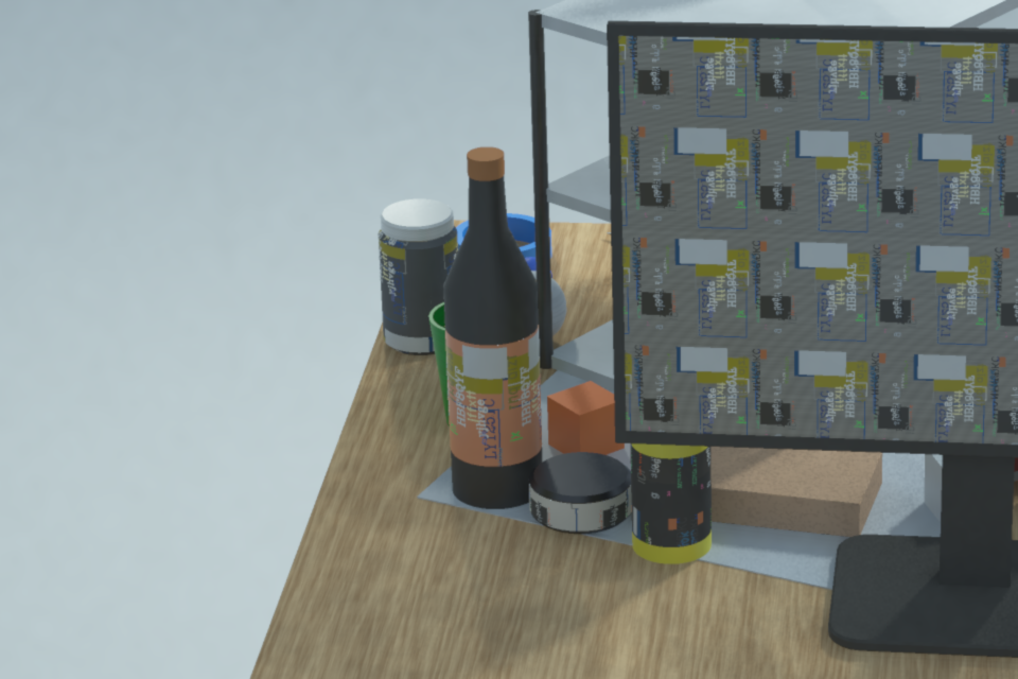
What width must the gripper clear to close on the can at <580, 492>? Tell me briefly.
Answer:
I'd put it at 0.3ft.
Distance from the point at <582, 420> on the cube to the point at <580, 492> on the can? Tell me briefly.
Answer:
The distance is about 0.4ft.
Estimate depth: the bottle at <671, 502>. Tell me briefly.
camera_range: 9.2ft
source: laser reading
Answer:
It's 9.2ft away.
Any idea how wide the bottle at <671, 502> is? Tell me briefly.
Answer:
0.2ft wide.
